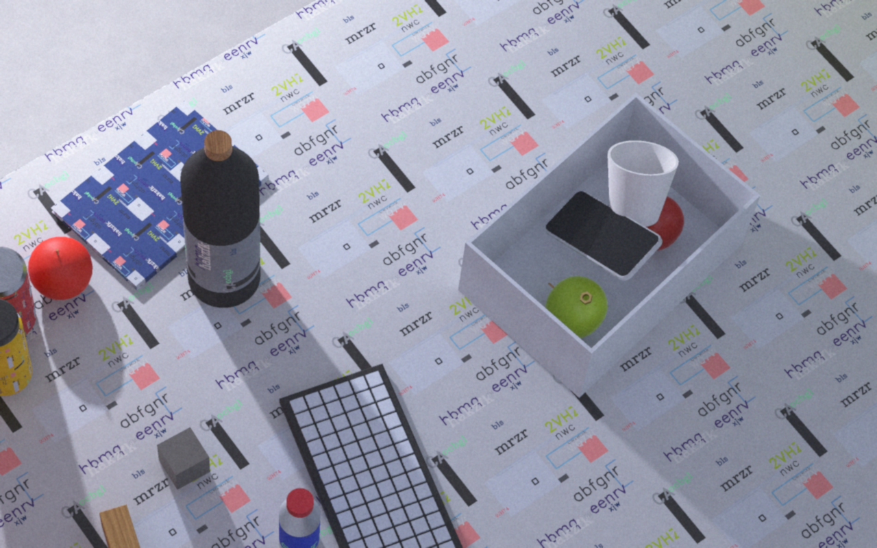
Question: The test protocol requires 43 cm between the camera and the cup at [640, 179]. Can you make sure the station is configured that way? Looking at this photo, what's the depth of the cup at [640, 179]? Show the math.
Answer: Actual span ≈ 7.4 cm
Edges: (608, 169), (668, 191)
Apparent span = √((668 - 608)² + (191 - 169)²) = 64 px
Focal length ≈ 2250 px
Distance = focal length · actual span / apparent span = 2250 · 7.4 / 64 = 260.2 cm
